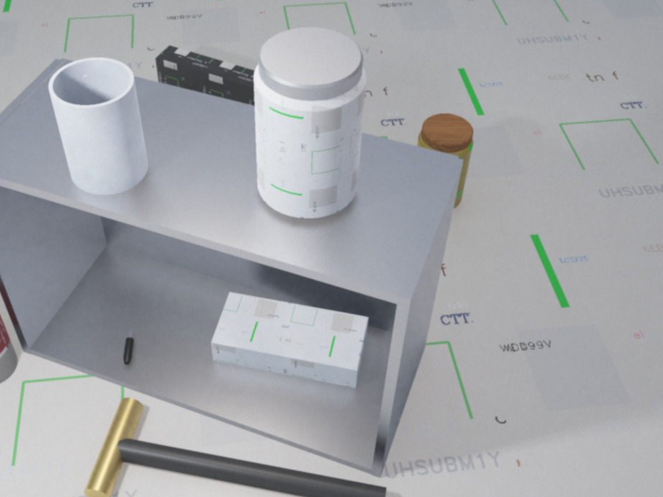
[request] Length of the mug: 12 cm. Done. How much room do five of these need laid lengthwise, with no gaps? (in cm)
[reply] 60
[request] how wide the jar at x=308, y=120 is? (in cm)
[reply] 8.6
